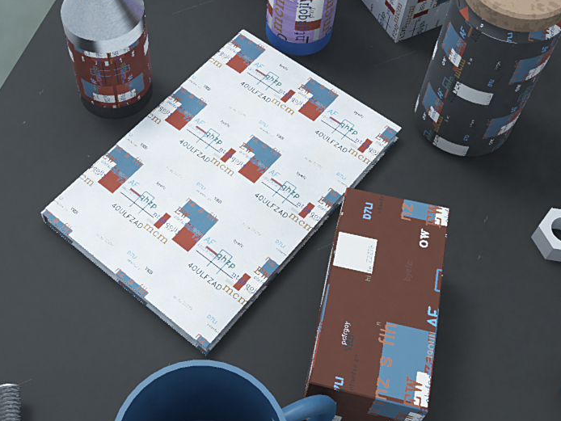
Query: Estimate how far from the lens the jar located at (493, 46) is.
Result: roughly 518 mm
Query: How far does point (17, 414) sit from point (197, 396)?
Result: roughly 114 mm
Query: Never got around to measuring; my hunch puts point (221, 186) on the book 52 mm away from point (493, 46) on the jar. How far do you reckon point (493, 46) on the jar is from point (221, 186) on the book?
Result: roughly 207 mm
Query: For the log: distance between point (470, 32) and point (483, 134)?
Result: roughly 99 mm
